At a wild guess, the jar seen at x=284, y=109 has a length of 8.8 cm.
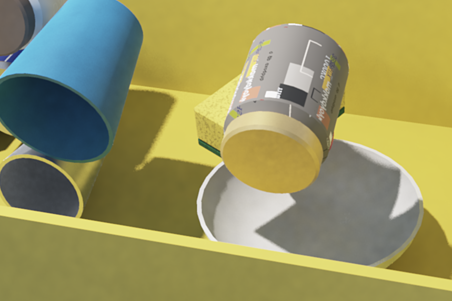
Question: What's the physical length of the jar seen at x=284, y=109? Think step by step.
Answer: Distance from the camera: about 59.1 cm
Edges: (258, 189), (312, 28)
Span in pixels = sqrt((312 - 258)^2 + (189 - 28)^2) = 170 px
Focal length: about 920 px
Real span = distance from the camera * span in pixels / focal length = 59.1 * 170 / 920 = 10.9 cm
